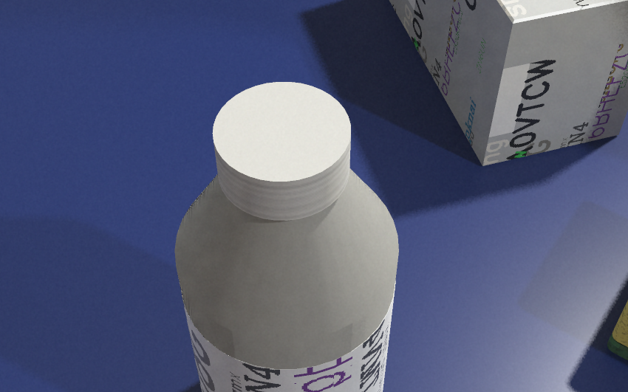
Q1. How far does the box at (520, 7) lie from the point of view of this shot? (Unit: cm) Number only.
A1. 31.1

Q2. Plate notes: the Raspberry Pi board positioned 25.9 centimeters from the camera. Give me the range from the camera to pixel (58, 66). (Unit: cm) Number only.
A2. 40.5

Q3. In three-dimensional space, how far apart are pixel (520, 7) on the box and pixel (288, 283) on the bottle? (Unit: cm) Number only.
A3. 16.1

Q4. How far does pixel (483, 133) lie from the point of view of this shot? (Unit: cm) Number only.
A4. 35.5

